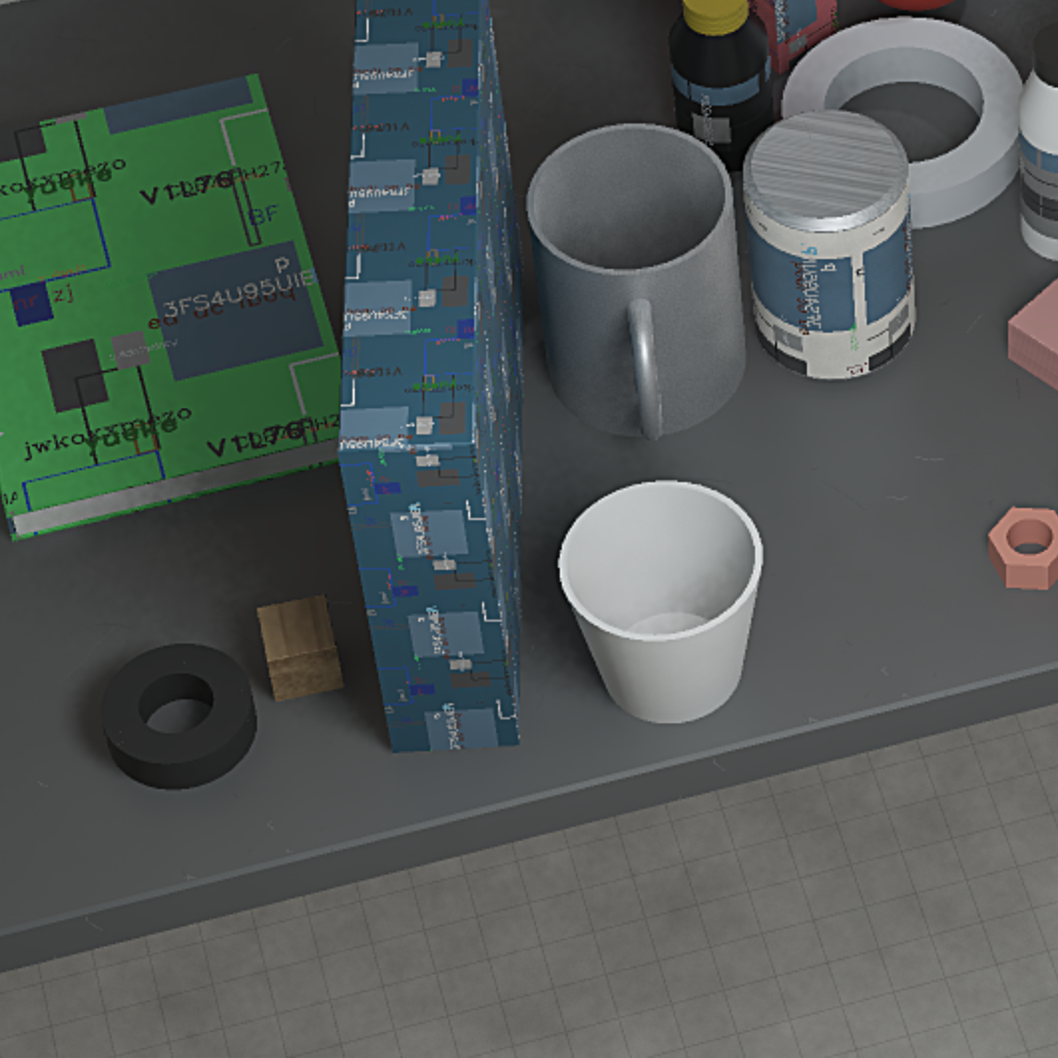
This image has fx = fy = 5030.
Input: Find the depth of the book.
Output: 230 cm
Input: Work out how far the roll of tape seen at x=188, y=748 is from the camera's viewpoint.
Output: 214 cm
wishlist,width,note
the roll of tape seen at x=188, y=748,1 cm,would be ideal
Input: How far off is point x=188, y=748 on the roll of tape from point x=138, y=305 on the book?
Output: 26 cm
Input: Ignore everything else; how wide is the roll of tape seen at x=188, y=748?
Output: 6 cm
